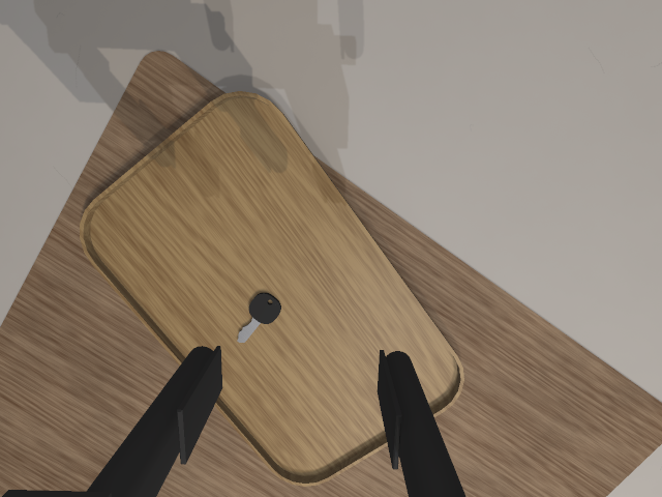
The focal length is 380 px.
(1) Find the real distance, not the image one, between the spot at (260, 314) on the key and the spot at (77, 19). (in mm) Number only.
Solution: 240
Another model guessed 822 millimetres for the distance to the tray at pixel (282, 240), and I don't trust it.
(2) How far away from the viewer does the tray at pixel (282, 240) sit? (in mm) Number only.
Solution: 278
